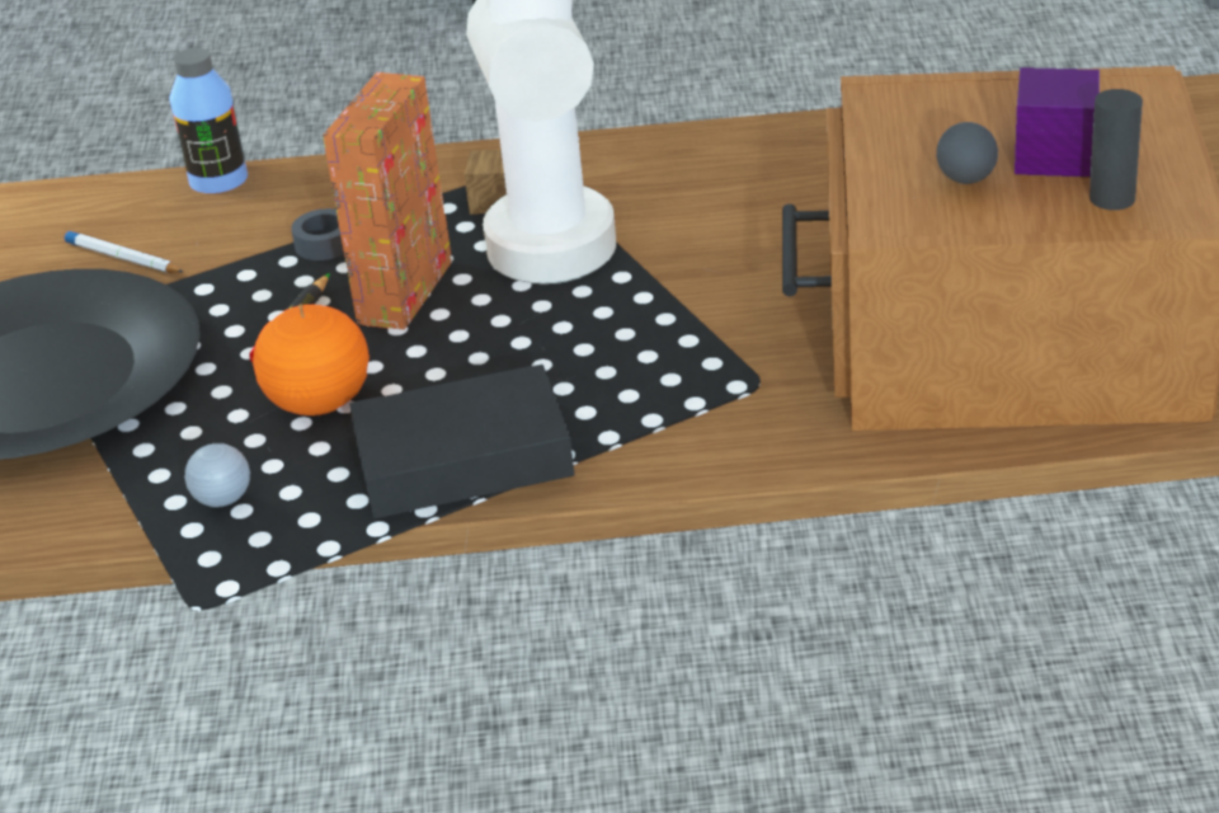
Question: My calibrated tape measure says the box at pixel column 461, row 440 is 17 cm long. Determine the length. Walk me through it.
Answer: True size ≈ 17.0 cm (as stated)
Answer: 17.0 cm
